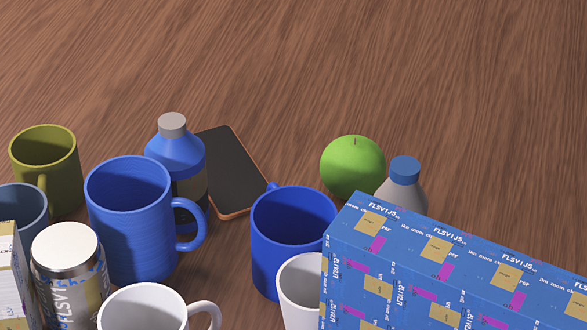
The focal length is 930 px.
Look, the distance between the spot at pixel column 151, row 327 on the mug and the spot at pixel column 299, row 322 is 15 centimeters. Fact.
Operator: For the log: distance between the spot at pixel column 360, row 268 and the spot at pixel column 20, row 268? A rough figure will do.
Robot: 36 centimeters
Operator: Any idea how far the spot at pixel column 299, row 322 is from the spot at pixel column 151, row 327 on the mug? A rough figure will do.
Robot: 15 centimeters
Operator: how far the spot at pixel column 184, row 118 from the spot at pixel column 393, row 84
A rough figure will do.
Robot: 39 centimeters
